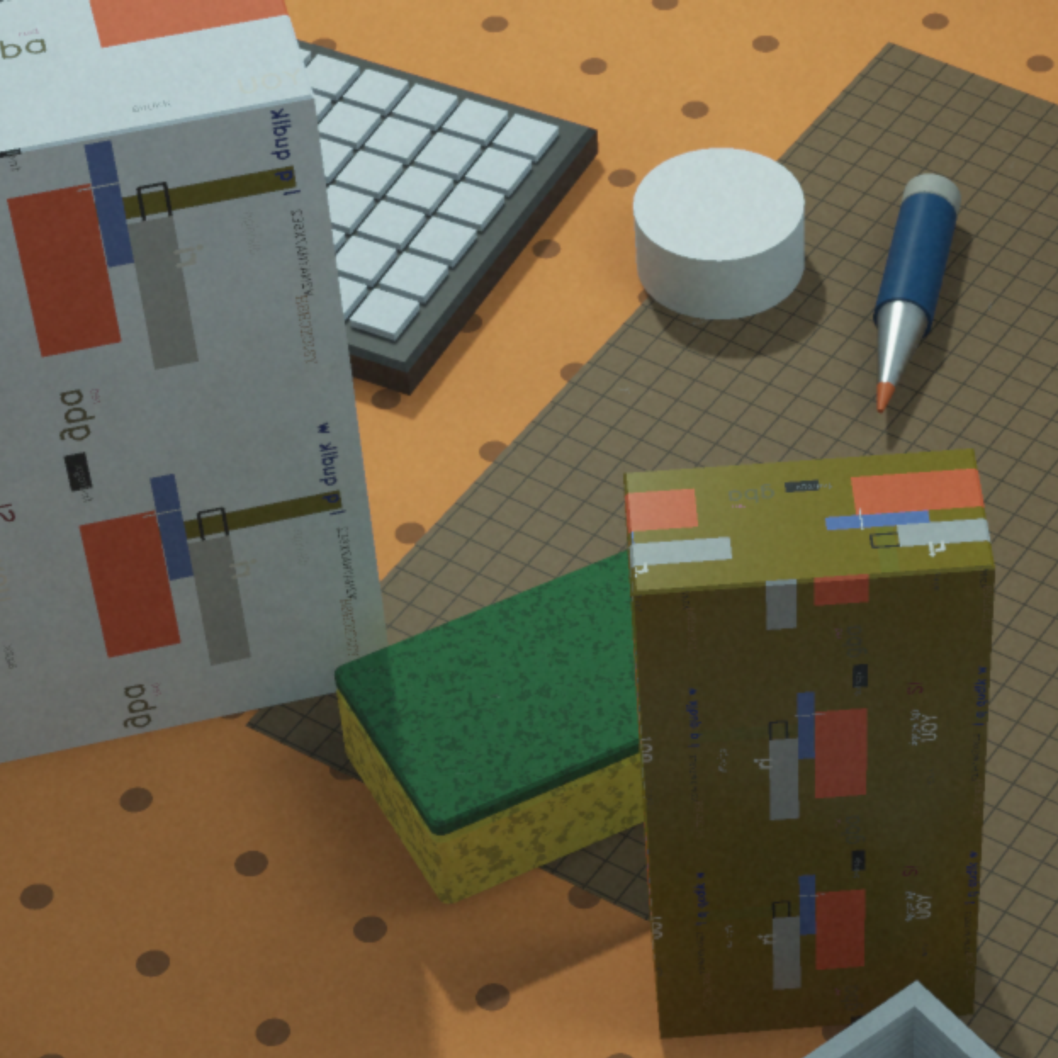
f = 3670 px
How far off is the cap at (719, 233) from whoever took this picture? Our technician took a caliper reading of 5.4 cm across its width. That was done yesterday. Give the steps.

Actual span ≈ 5.4 cm (your figure)
Endpoints: (635, 233), (804, 233)
Span in the image = 804 − 635 = 169 px
Depth = focal length × actual span ÷ span in the image = 3670 × 5.4 ÷ 169 = 117.3 cm
